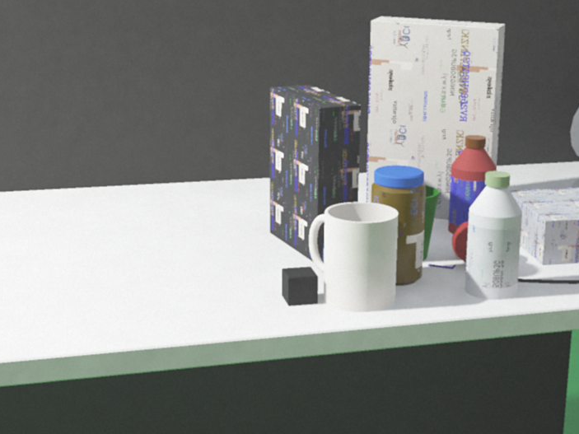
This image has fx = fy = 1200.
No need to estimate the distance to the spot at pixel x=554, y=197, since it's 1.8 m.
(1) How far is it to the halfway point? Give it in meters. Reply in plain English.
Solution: It works out to 0.9 m.
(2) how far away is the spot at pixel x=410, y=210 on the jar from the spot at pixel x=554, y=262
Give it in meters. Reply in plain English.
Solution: I get 0.26 m.
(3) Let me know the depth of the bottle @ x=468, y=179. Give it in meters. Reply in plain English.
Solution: The camera is 1.8 m from the bottle @ x=468, y=179.
